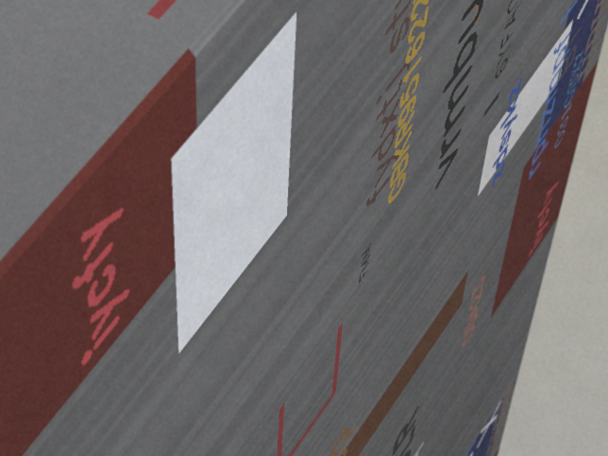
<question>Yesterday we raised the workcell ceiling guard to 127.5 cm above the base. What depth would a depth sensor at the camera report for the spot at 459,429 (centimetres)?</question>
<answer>39.3</answer>
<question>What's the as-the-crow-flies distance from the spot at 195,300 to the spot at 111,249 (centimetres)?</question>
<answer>3</answer>
